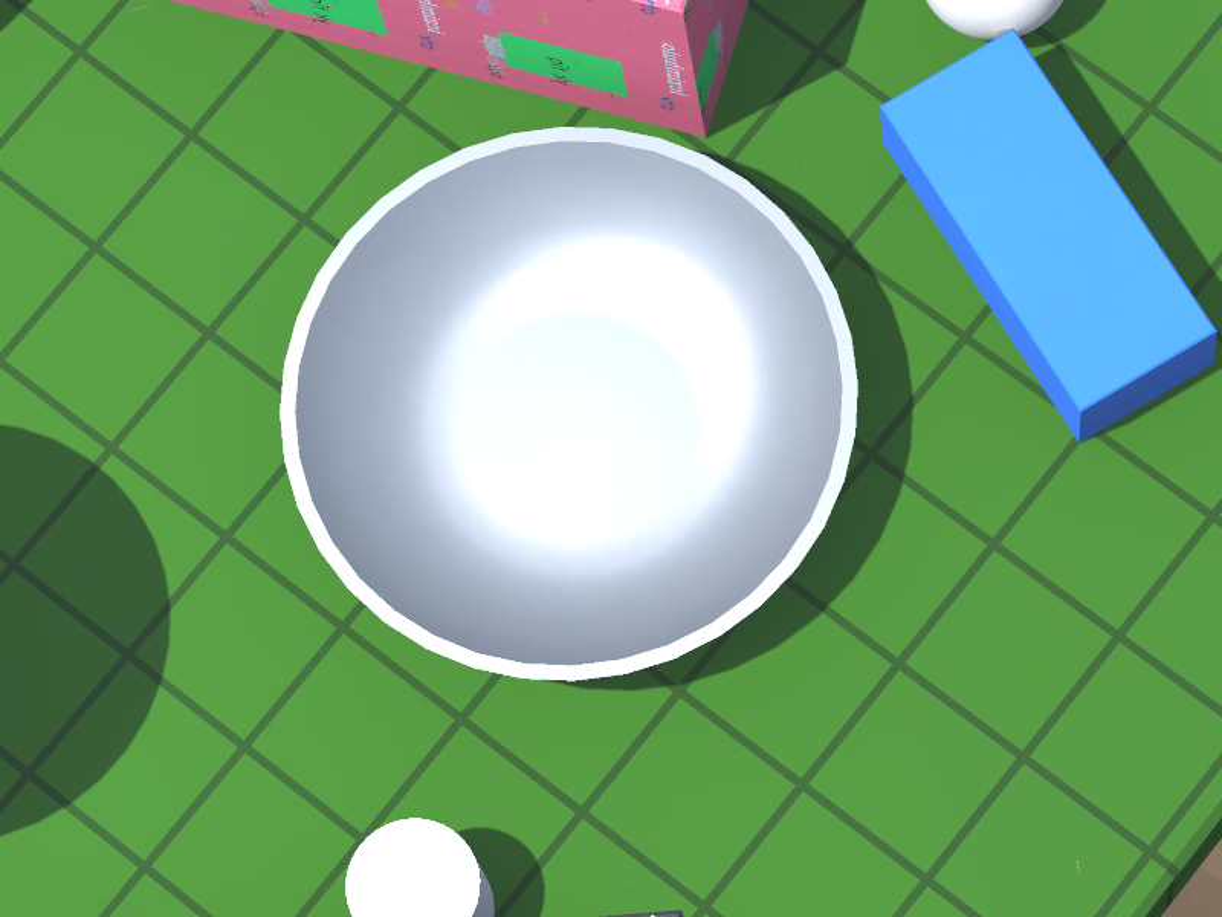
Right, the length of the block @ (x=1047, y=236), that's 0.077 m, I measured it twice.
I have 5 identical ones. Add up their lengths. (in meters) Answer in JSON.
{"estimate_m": 0.385}
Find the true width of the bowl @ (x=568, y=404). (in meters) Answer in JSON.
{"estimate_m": 0.112}
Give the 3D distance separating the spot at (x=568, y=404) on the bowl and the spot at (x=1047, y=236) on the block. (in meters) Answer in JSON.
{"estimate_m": 0.101}
